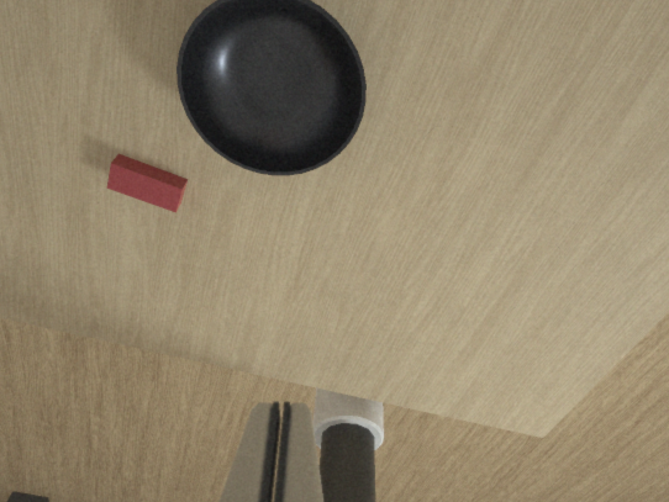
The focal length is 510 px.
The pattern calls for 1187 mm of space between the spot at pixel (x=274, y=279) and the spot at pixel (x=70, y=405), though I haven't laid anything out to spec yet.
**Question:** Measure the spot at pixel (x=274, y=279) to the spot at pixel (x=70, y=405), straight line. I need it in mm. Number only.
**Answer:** 1595

